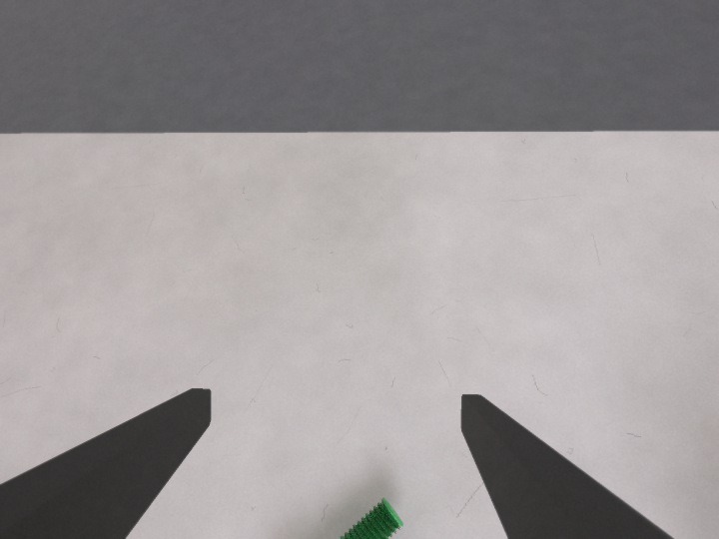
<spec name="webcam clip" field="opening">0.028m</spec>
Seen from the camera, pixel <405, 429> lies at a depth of 0.18m.
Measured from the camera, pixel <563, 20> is 1.334m away.
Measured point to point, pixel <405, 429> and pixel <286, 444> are 0.052m apart.
